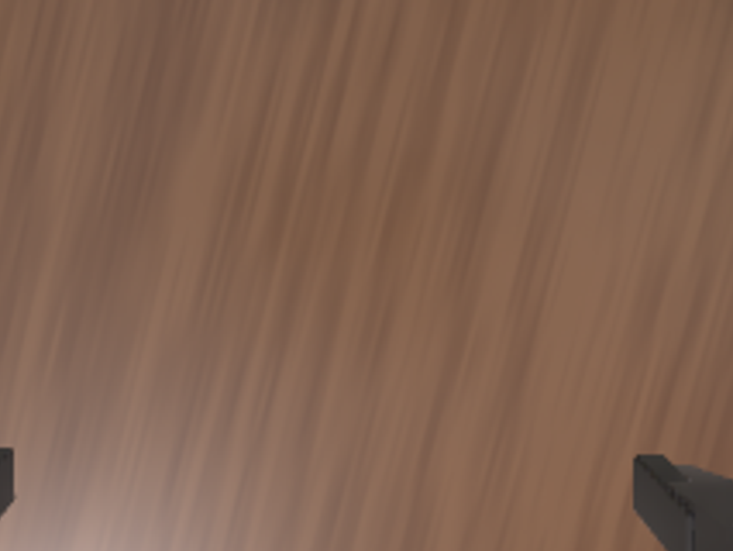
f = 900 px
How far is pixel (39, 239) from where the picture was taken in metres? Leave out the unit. 0.228
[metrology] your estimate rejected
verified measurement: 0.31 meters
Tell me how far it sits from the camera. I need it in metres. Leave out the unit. 0.31
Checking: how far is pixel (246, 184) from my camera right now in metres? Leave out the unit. 0.309
